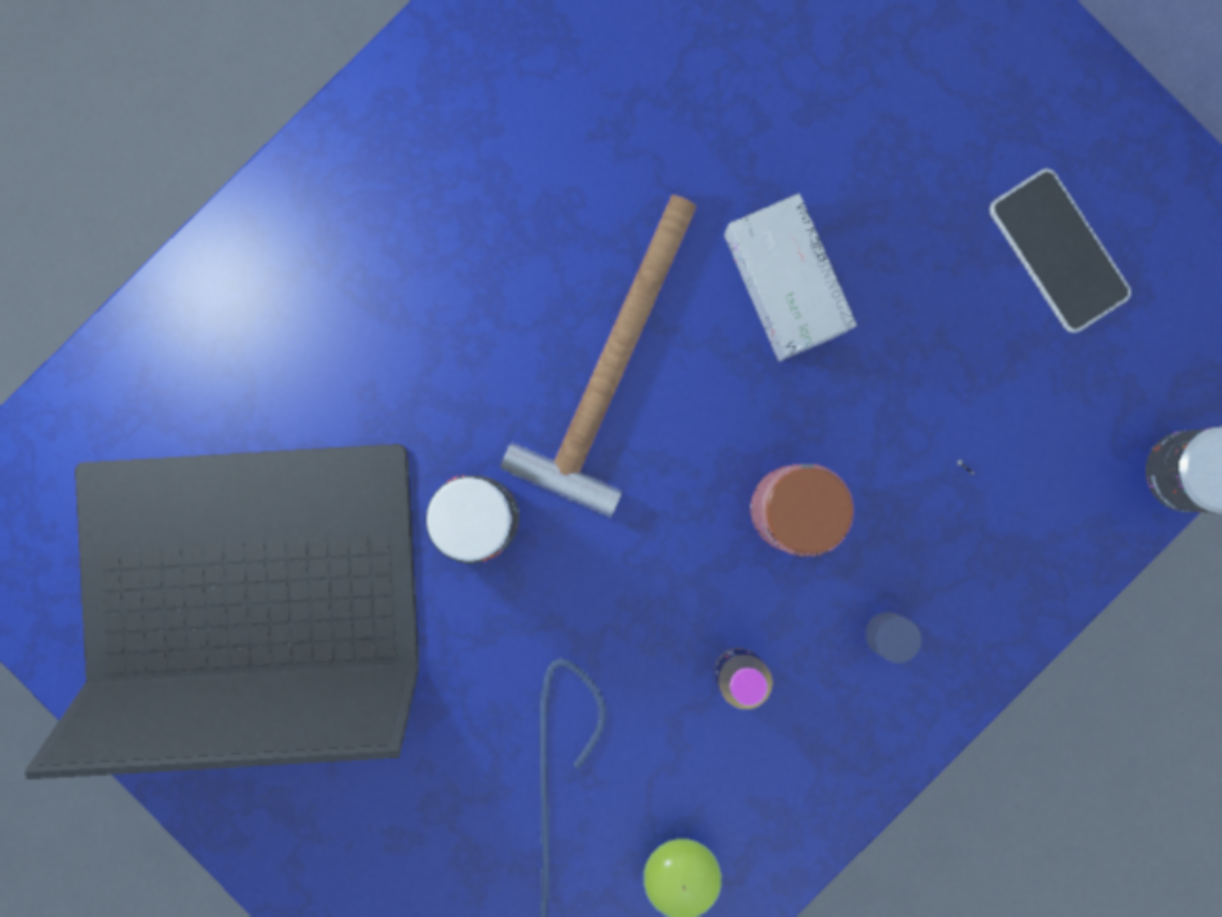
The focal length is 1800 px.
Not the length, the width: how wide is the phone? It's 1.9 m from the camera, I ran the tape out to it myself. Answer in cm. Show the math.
Depth ≈ 190.0 cm (as stated)
Edges: (1029, 270), (1090, 231)
Apparent span = √((1090 − 1029)² + (270 − 231)²) = 72 px
Physical span = depth × apparent span ÷ focal length = 190.0 × 72 ÷ 1800 = 7.6 cm
